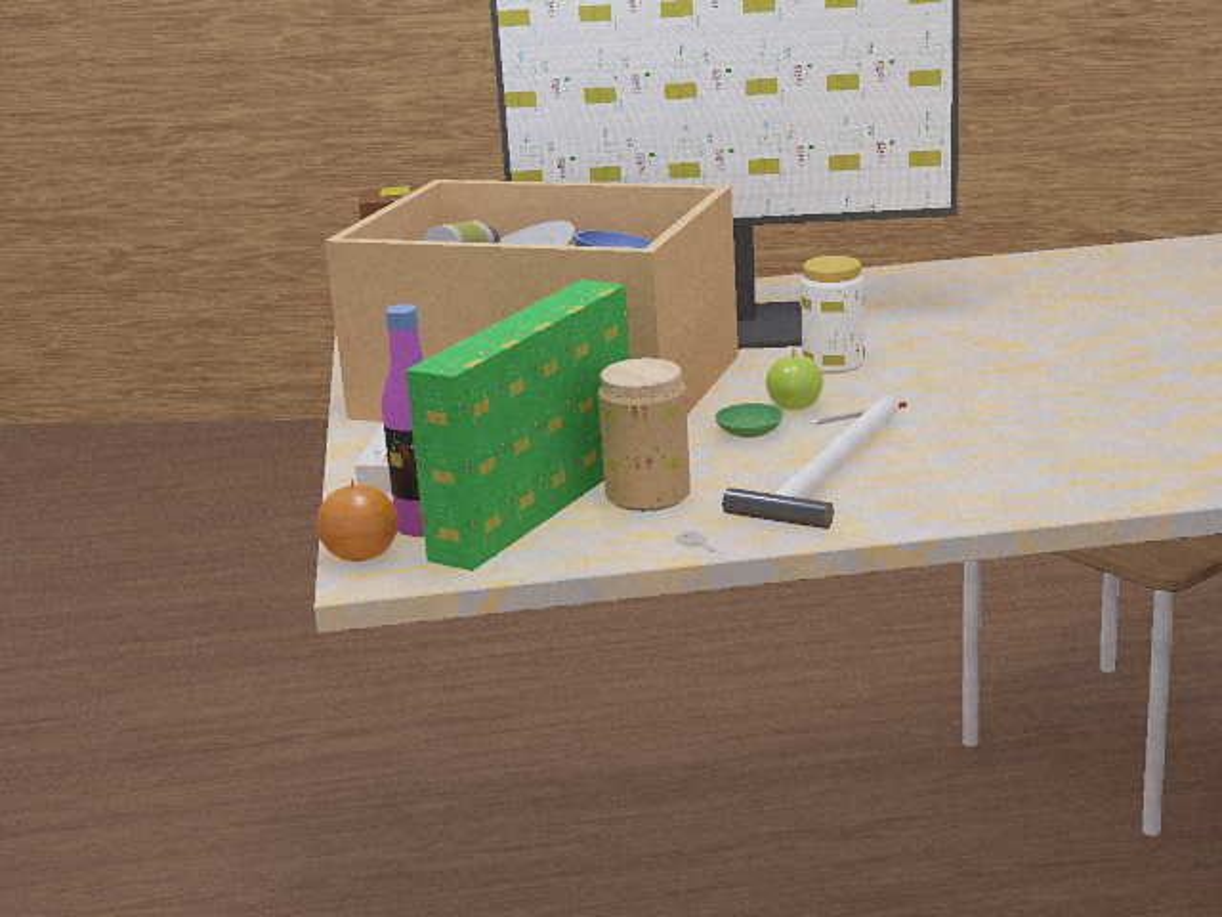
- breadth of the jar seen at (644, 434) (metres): 0.09
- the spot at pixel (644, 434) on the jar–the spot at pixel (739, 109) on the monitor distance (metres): 0.64
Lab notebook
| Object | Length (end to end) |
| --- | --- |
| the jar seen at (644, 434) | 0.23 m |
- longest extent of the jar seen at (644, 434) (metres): 0.23
